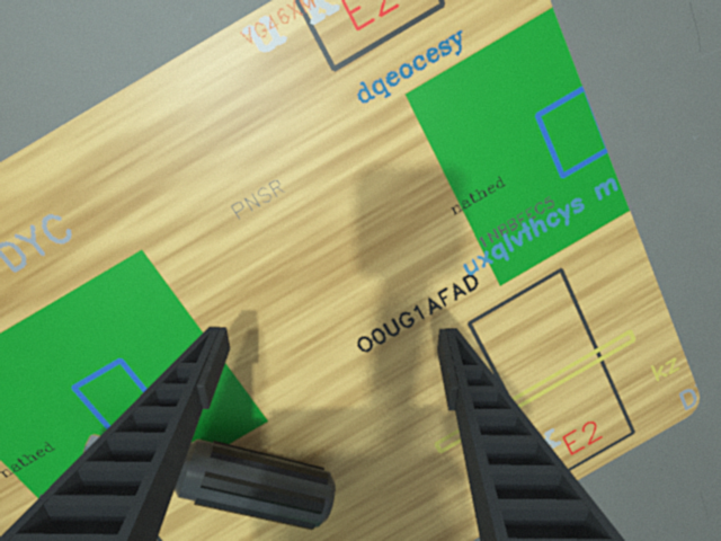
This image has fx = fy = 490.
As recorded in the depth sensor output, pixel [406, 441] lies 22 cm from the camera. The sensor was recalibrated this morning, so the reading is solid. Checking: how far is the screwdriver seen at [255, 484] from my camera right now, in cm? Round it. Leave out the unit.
19
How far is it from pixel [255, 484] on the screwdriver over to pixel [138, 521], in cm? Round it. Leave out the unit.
10
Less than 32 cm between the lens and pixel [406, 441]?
yes
